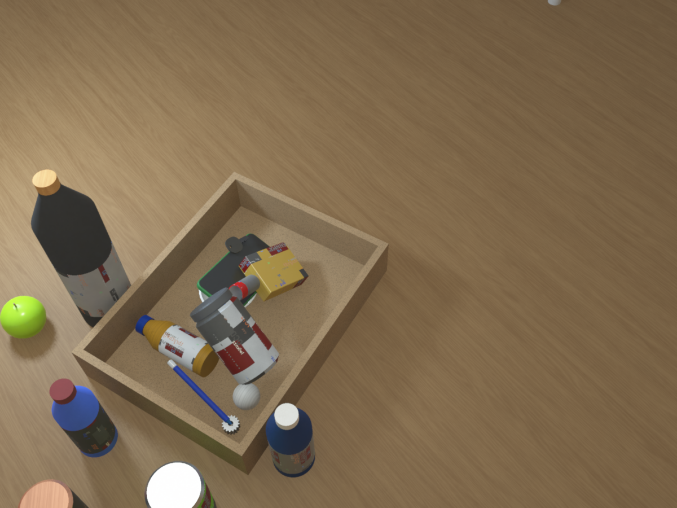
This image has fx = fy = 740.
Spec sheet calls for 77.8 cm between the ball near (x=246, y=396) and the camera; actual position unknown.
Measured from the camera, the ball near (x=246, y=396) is 105.1 cm away.
